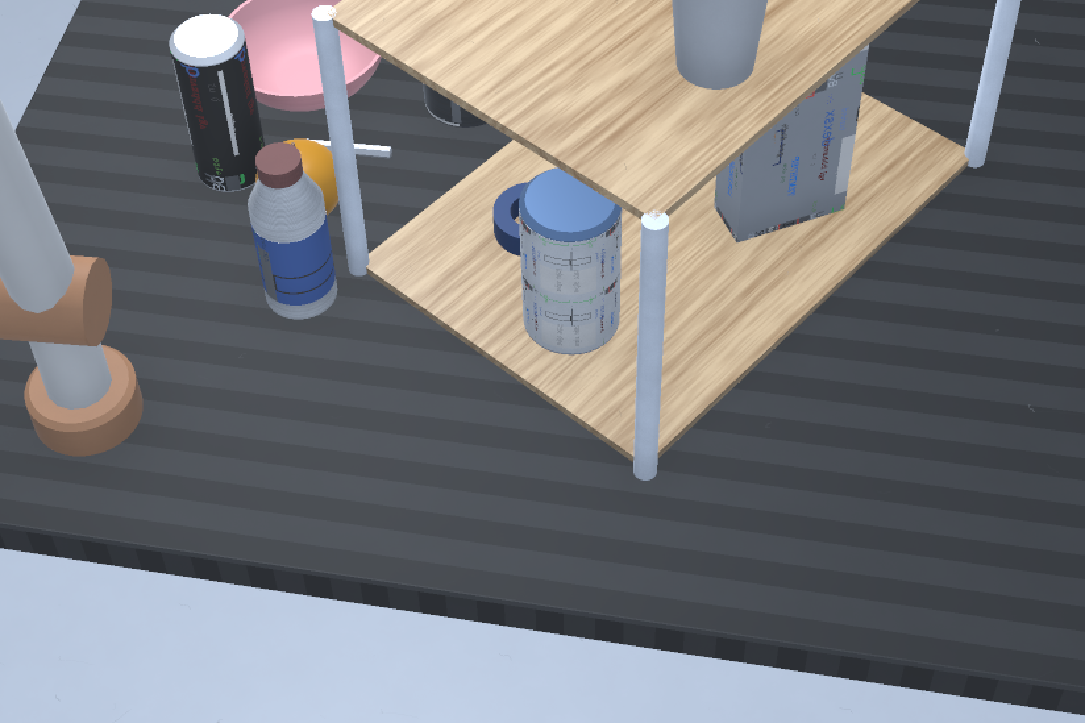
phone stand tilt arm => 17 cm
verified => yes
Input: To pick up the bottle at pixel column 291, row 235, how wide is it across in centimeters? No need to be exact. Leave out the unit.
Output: 5
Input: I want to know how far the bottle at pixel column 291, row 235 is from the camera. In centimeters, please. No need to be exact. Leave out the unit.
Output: 125
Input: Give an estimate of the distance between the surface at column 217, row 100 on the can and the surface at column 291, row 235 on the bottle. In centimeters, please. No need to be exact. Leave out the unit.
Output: 14
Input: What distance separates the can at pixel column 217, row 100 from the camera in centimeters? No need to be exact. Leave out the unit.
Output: 133
